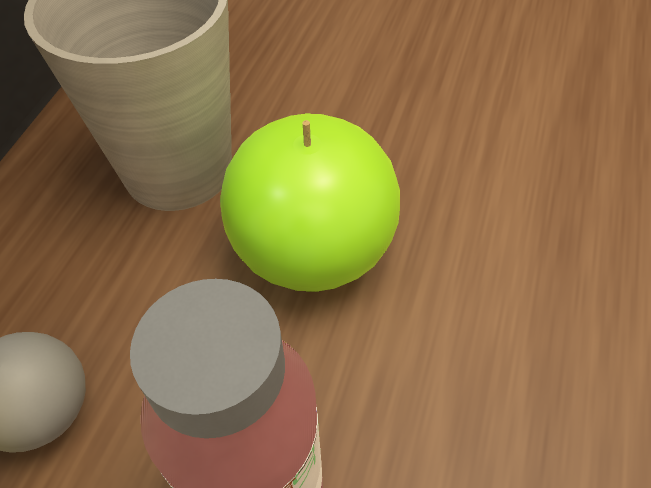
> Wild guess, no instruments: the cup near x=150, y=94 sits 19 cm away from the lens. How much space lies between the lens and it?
22.2 cm
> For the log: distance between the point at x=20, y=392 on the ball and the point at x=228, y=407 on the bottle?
11 cm
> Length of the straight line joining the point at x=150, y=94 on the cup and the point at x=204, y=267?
7.8 cm
